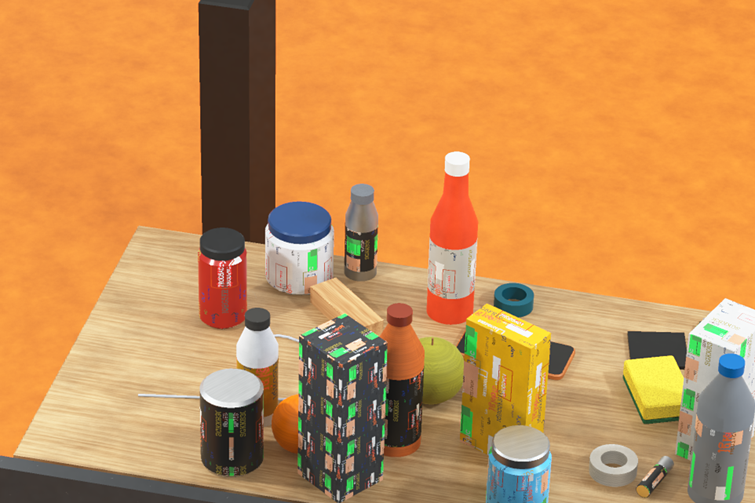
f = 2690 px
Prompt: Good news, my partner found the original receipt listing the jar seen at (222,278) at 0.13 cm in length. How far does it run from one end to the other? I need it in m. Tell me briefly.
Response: It looks closer to 0.13 m, so I'd double-check that 0.13 cm.

